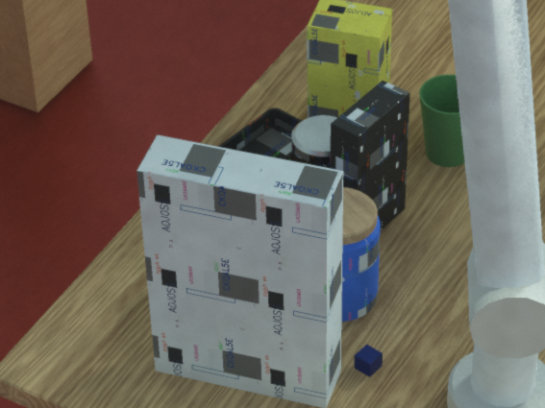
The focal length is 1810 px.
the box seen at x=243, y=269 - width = 0.2 meters
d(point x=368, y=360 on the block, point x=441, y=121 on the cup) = 0.36 meters
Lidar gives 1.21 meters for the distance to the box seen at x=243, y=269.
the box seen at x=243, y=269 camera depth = 1.21 meters
